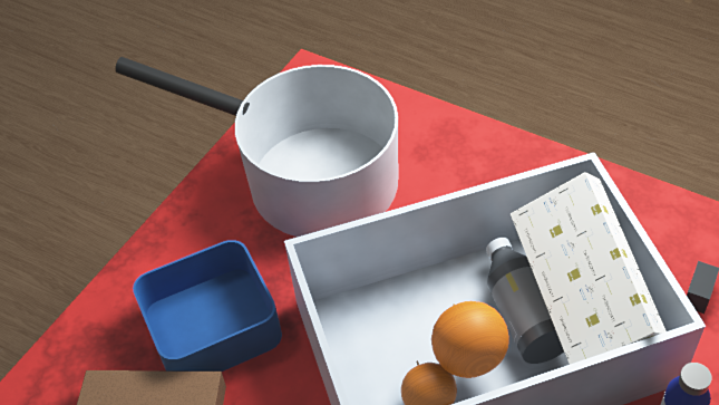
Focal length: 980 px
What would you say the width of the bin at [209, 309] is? I'd estimate 142 mm.
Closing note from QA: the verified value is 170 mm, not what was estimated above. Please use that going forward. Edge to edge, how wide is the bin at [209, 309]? According to the information above, 170 mm.
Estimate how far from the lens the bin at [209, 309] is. That's 1398 mm.
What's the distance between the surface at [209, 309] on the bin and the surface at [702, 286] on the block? 701 mm
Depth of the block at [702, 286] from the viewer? The depth is 1388 mm.
